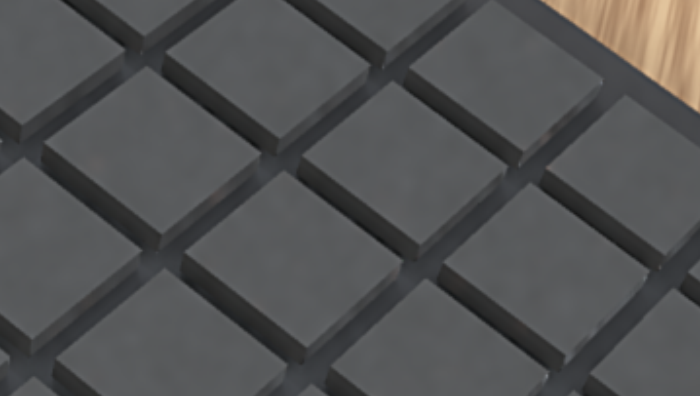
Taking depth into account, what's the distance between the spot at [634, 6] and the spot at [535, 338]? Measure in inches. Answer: 2.8 inches
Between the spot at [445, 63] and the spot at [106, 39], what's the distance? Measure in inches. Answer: 1.5 inches
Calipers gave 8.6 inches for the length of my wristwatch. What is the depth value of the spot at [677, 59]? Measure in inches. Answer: 11.8 inches
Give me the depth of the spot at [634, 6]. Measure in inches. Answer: 12 inches
